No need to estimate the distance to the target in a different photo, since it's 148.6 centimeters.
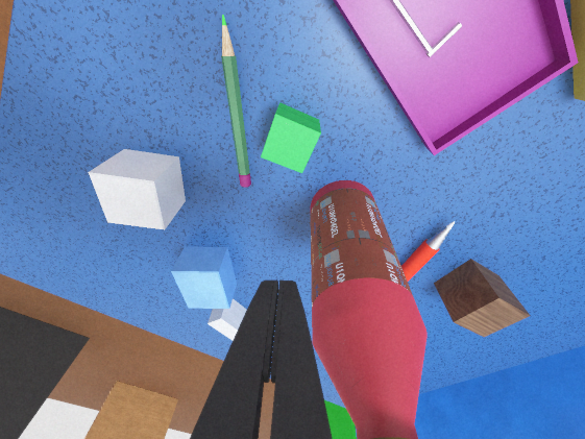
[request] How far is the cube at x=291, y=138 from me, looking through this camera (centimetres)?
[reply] 17.8 centimeters
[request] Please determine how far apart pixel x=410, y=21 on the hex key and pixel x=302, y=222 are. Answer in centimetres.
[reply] 18.2 centimeters
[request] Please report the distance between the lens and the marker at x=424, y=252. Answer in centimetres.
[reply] 26.5 centimeters
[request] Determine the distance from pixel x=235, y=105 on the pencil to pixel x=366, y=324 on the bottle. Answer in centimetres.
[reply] 17.3 centimeters
